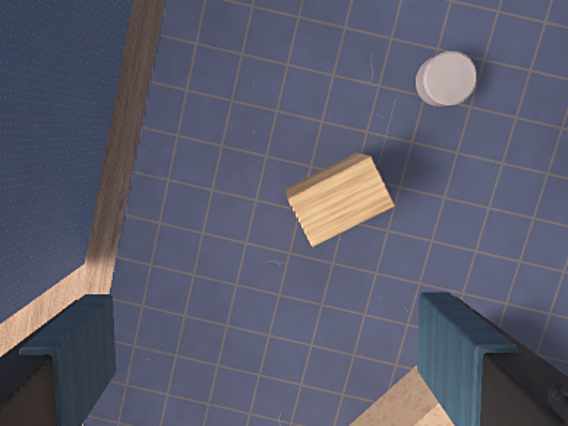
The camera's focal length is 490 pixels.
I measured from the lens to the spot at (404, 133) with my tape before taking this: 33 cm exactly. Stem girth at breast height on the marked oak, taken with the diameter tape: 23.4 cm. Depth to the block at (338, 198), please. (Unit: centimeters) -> The camera is 28.7 cm from the block at (338, 198).
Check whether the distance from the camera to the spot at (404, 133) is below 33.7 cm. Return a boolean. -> True
